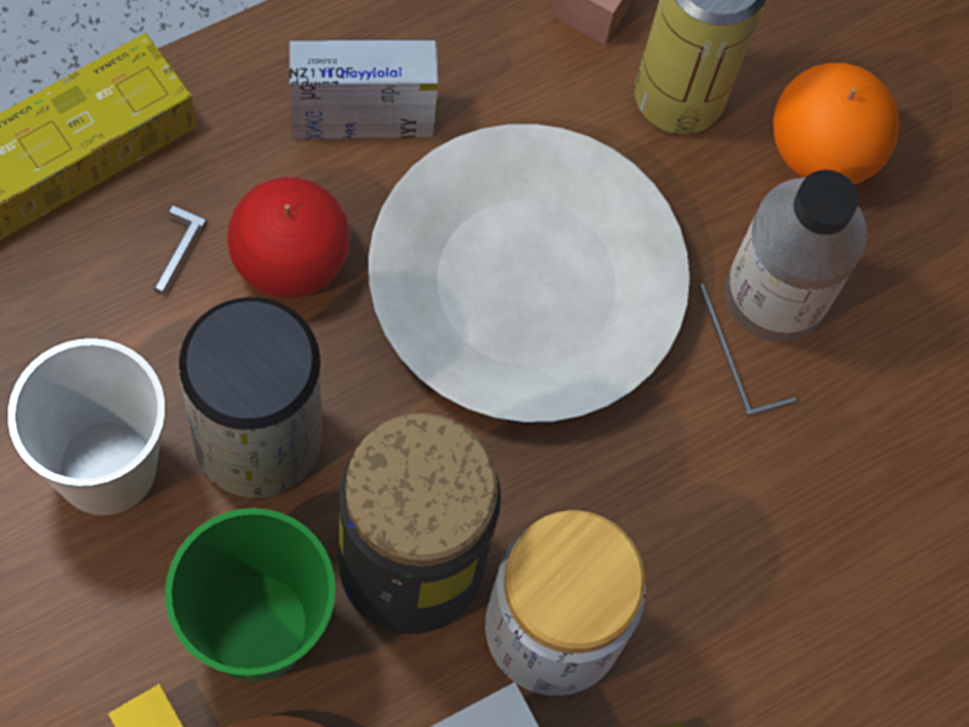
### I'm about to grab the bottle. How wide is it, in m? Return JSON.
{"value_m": 0.056}

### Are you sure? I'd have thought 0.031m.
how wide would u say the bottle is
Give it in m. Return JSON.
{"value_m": 0.056}

